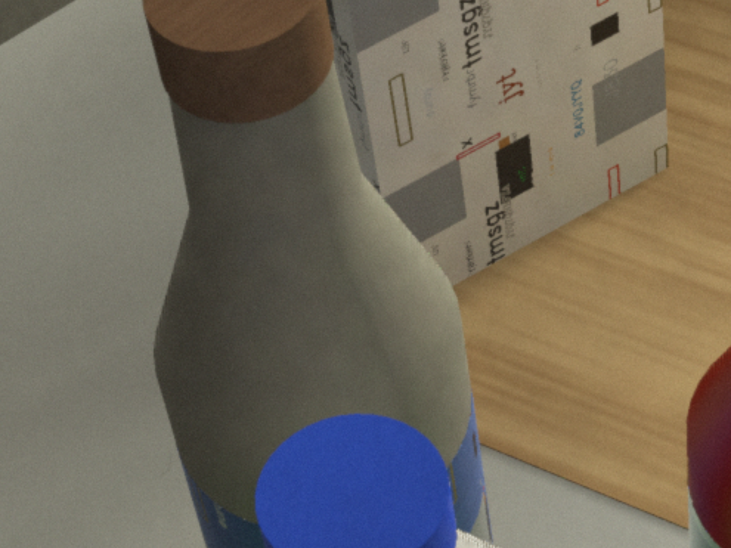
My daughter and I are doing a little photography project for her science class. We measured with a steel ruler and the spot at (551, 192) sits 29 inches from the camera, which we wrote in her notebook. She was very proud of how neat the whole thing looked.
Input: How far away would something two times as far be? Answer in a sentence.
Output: It works out to 58 inches.
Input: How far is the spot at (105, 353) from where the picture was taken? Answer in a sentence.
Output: The camera sees the spot at (105, 353) at a depth of 29.2 inches.
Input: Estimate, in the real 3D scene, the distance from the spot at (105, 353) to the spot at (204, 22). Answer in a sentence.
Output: The spot at (105, 353) and the spot at (204, 22) are 11.6 inches apart.
